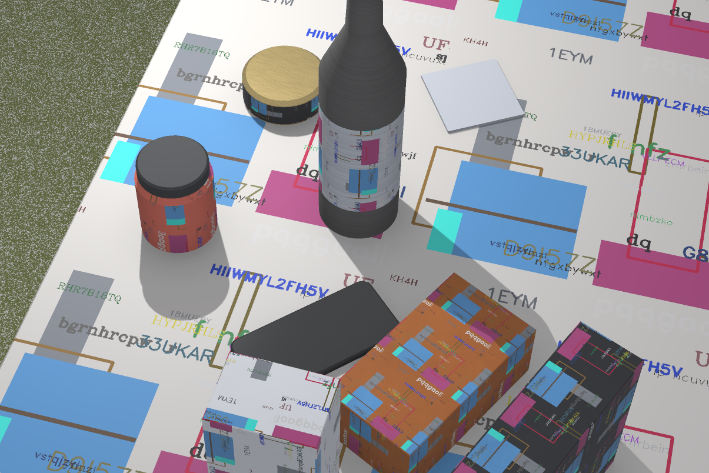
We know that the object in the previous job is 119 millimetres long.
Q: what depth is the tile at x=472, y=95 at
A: 1520 millimetres.
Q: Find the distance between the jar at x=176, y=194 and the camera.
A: 1323 millimetres.
